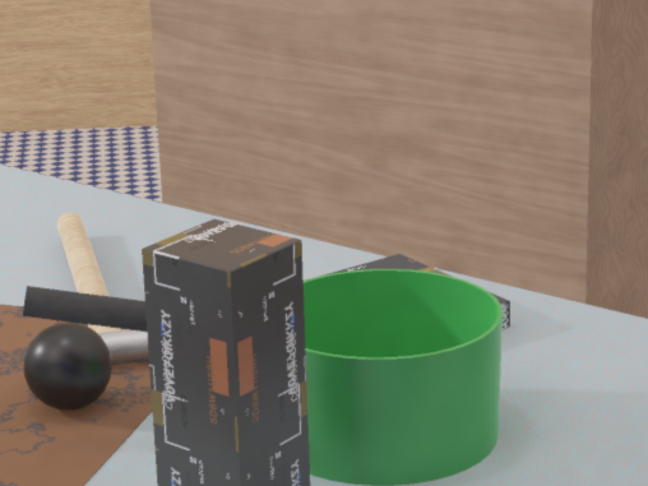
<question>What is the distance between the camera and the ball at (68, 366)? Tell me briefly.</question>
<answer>The camera sees the ball at (68, 366) at a depth of 134.9 centimetres.</answer>
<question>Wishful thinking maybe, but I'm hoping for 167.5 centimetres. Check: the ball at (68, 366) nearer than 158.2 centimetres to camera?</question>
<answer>Yes</answer>
